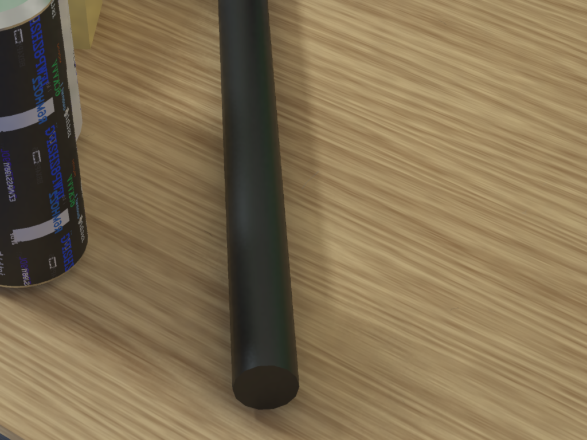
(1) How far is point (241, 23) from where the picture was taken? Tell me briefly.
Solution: 70.2 centimeters.
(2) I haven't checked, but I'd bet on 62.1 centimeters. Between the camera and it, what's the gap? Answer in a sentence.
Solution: The depth is 70.2 centimeters.
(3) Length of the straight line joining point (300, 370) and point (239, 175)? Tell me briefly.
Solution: Approximately 9.6 centimeters.
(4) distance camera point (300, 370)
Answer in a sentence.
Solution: It's about 57.1 centimeters away.
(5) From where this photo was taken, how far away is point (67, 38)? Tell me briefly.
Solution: Maybe 63.5 centimeters.
